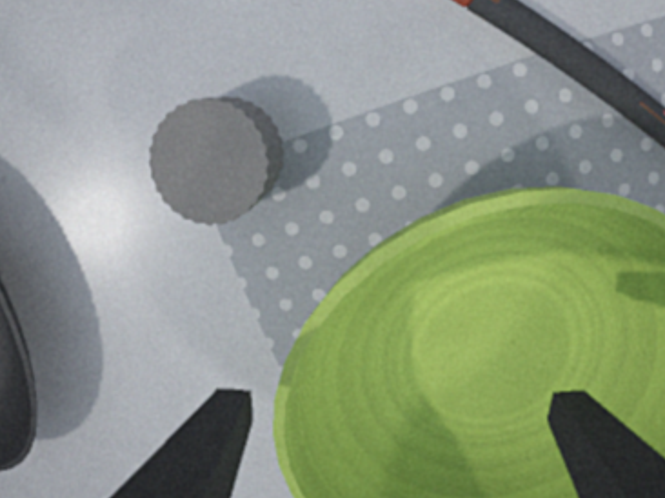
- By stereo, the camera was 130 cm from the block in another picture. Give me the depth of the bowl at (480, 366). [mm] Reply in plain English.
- Seen from the camera, the bowl at (480, 366) lies at a depth of 165mm.
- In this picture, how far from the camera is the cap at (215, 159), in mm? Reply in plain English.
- Measured from the camera, the cap at (215, 159) is 134mm away.
